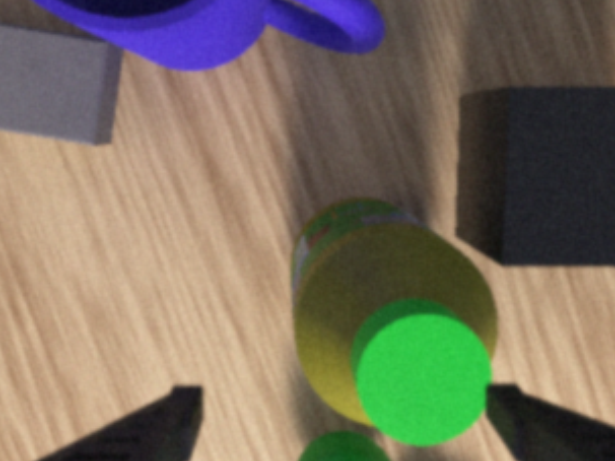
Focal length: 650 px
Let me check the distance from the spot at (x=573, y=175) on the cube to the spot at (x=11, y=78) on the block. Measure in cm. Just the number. 18.6
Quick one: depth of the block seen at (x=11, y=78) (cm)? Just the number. 21.7
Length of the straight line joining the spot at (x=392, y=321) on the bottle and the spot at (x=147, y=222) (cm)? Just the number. 13.7
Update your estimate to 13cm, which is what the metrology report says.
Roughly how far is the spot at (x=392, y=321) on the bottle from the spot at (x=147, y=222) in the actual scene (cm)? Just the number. 13
